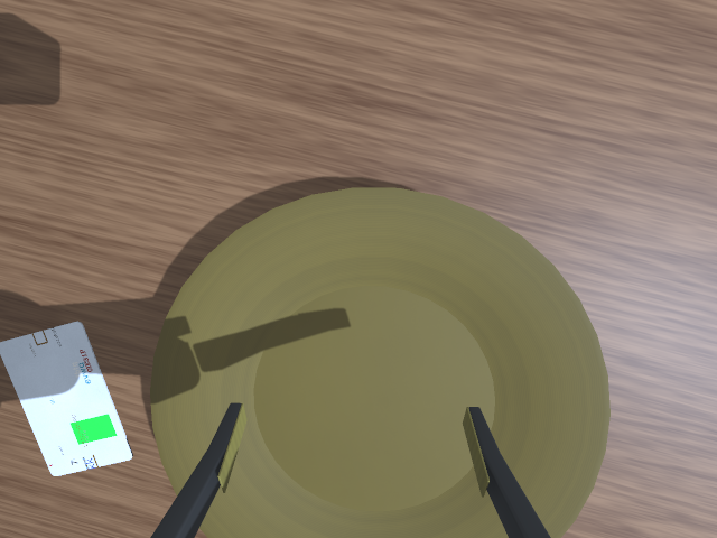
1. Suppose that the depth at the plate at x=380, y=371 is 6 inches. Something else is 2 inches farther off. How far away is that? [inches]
8 inches
